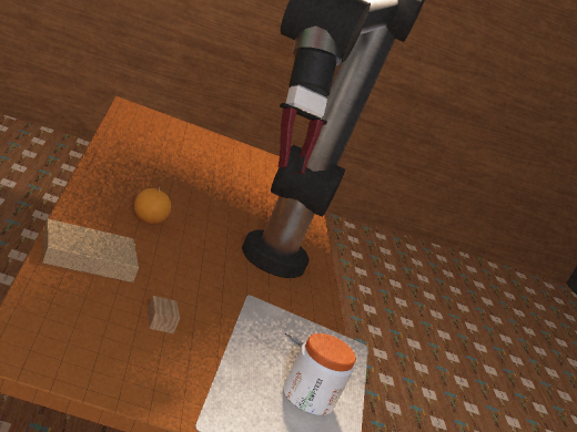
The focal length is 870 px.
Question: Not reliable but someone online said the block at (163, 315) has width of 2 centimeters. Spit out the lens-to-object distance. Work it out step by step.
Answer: Real size ≈ 5.2 cm
Edge pixels: (148, 311), (178, 318)
Size in pixels = √((178 − 148)² + (318 − 311)²) = 31 px
Distance from the camera = focal length × real size ÷ size in pixels = 870 × 5.2 ÷ 31 = 145.9 cm
